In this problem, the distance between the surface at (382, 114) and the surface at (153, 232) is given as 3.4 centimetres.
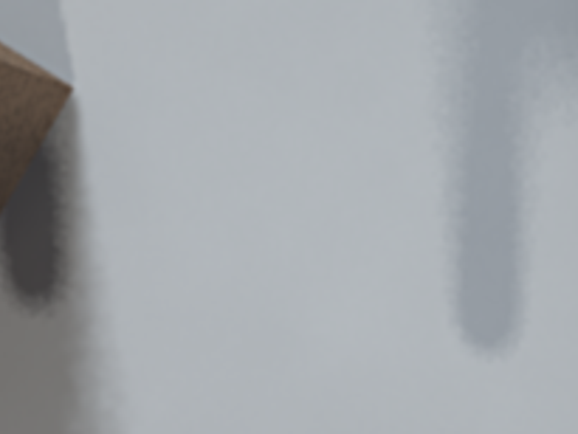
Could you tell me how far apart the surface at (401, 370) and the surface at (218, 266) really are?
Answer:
approx. 2.8 centimetres
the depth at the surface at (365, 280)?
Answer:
approx. 14.6 centimetres
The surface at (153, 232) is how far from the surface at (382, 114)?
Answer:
3.4 centimetres
